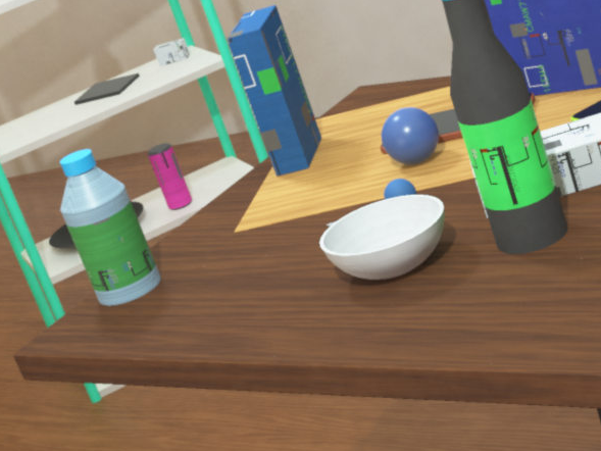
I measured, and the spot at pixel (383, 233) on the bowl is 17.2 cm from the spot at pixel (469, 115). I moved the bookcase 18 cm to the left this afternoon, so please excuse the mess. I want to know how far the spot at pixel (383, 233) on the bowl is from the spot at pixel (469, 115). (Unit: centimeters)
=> 17.2 cm
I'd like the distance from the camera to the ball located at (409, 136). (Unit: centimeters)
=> approximately 141.4 cm
